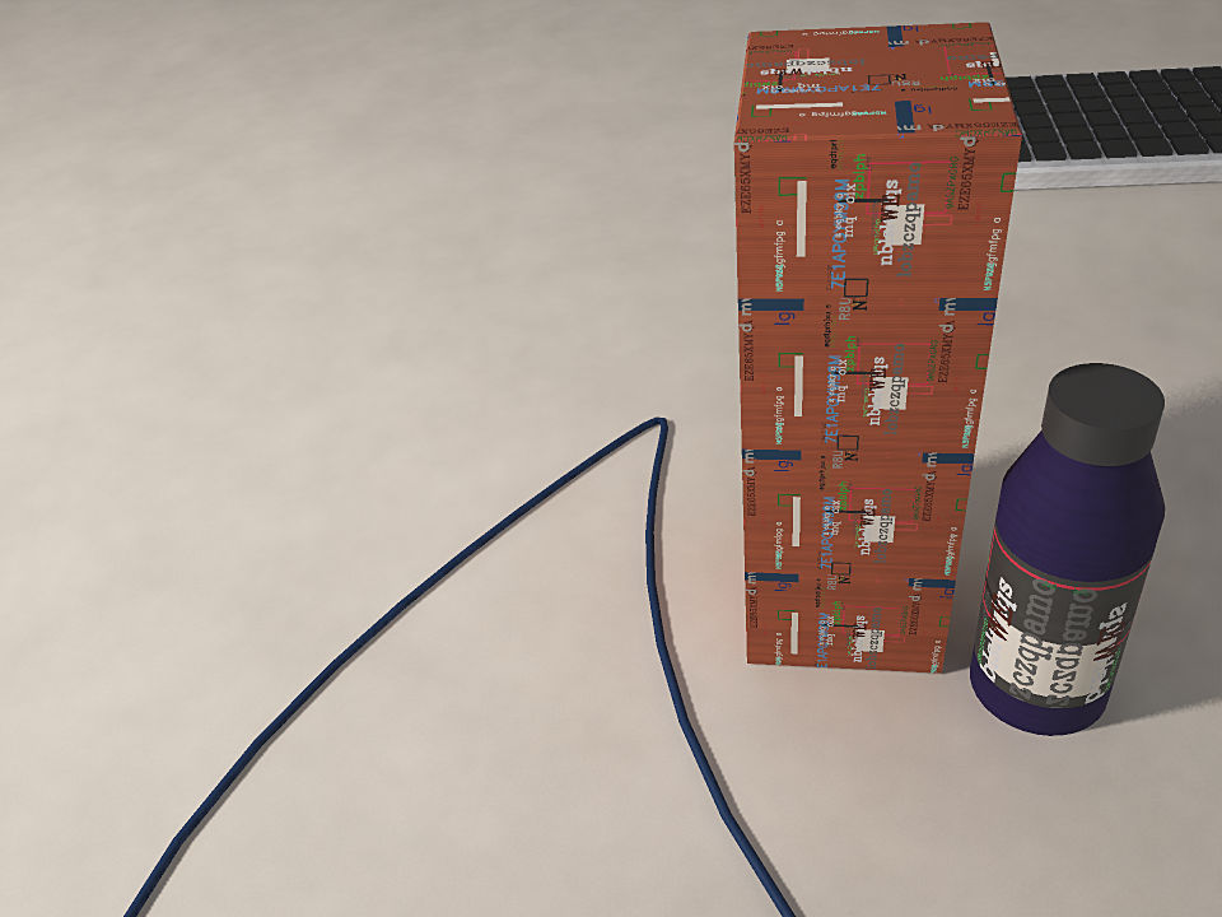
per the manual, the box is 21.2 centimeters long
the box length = 21.2 centimeters.
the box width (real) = 6.8 centimeters.
